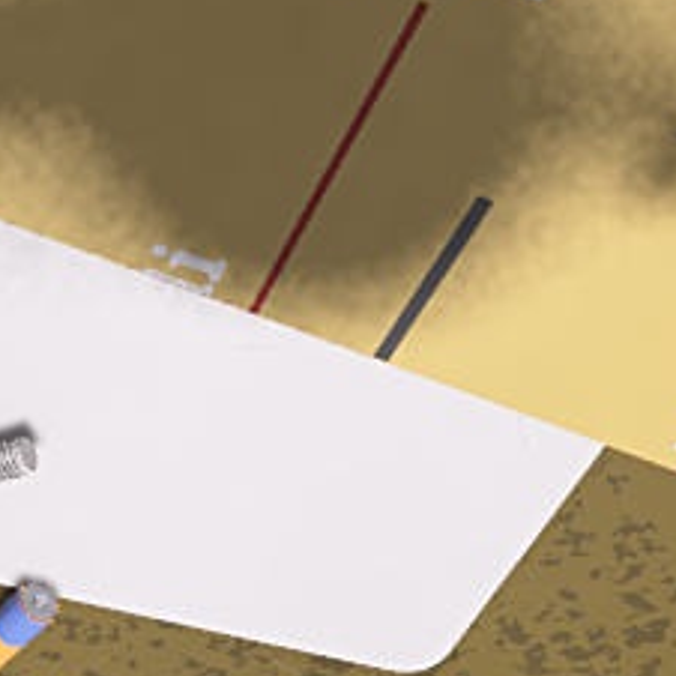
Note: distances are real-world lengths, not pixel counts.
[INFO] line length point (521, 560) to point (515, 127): 12 cm.
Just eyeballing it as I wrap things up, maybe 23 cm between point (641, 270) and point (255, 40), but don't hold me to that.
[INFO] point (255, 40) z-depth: 16 cm.
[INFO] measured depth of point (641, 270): 19 cm.
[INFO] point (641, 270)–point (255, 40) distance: 8 cm.
